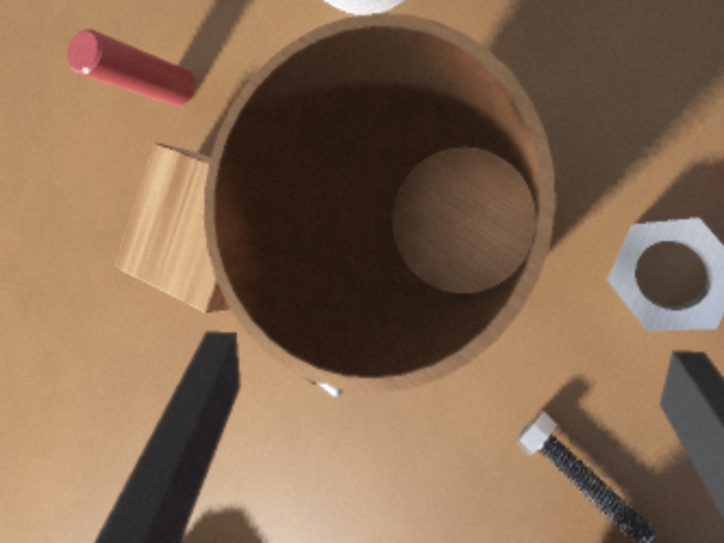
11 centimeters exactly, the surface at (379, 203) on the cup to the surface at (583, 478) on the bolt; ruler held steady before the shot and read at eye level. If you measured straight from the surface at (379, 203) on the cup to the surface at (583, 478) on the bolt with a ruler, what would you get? 11 centimeters
